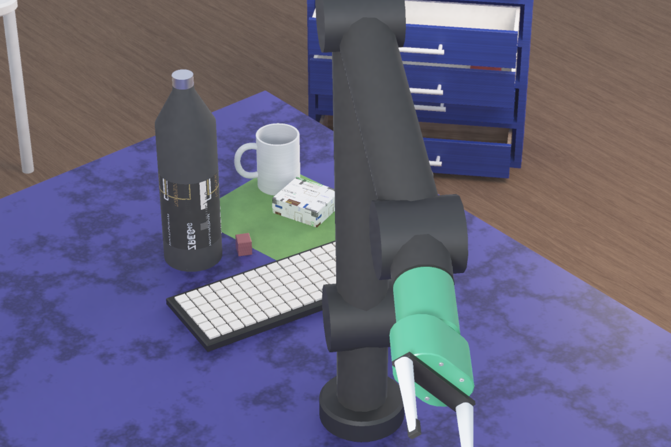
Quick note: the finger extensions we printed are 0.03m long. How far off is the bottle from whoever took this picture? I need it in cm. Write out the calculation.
Actual span ≈ 8.6 cm
Endpoints: (158, 172), (217, 168)
Span in pixels = √((217 - 158)² + (172 - 168)²) = 59 px
Focal length ≈ 1660 px
Distance from the camera = focal length × actual span / span in pixels = 1660 × 8.6 / 59 = 242.0 cm
